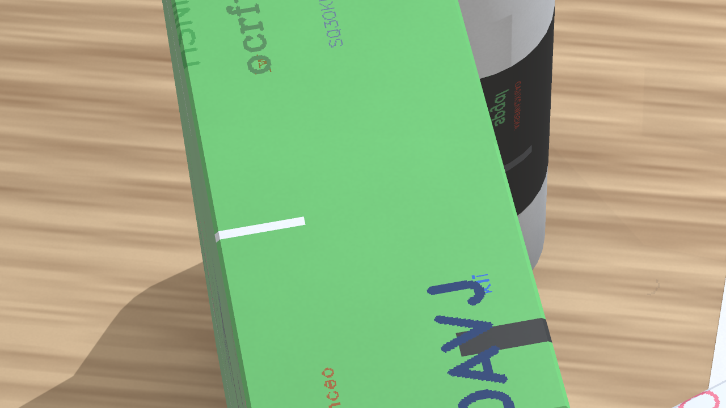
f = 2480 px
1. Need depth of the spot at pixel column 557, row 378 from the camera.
17.4 inches
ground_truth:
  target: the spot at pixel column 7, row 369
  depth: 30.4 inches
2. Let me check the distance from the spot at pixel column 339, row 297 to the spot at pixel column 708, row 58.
16 inches
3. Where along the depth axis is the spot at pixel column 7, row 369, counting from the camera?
30.4 inches
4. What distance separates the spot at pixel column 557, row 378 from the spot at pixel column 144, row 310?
14.1 inches
